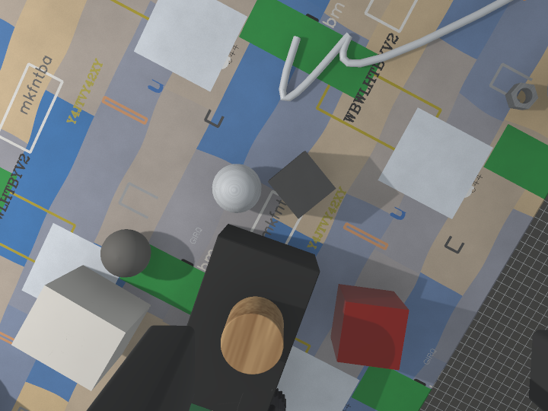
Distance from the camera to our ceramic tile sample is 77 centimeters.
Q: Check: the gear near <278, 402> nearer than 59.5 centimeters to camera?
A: Yes
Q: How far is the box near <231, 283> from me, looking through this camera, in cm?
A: The box near <231, 283> is at a depth of 32.9 centimeters.
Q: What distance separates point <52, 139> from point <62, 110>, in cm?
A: The segment joining point <52, 139> and point <62, 110> has a length of 2.6 centimeters.
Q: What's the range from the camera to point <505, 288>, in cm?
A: The z-distance from the camera to point <505, 288> is 129.5 centimeters.
